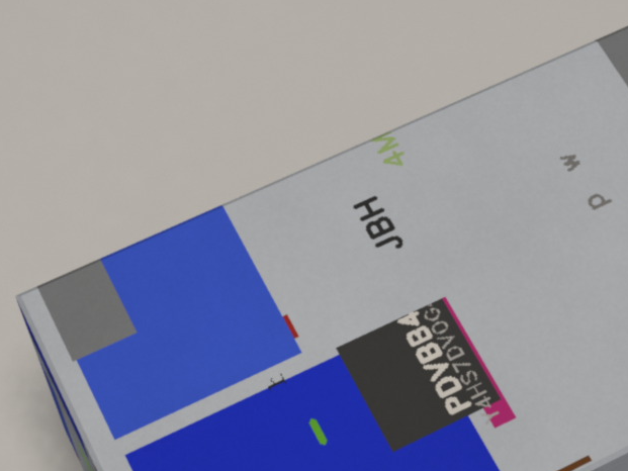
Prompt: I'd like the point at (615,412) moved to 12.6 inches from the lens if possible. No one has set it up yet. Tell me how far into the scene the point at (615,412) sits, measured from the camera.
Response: 9.9 inches

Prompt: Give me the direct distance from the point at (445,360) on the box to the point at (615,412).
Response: 1.1 inches

